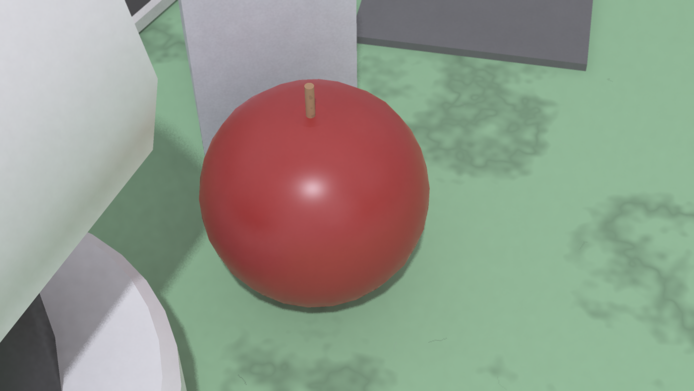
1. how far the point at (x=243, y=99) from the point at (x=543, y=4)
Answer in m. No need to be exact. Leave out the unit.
0.13
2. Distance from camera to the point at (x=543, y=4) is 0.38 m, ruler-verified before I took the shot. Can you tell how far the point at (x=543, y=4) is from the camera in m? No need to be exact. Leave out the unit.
0.38
